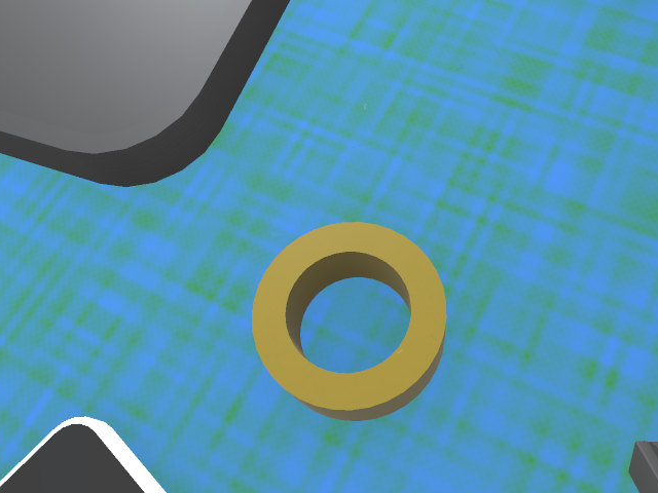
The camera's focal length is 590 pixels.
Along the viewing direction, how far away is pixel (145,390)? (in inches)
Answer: 6.7 inches
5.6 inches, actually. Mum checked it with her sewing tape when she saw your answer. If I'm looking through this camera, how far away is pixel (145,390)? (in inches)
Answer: 5.6 inches
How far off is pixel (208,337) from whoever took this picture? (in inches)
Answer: 5.7 inches
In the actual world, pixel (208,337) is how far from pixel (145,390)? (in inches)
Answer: 0.7 inches
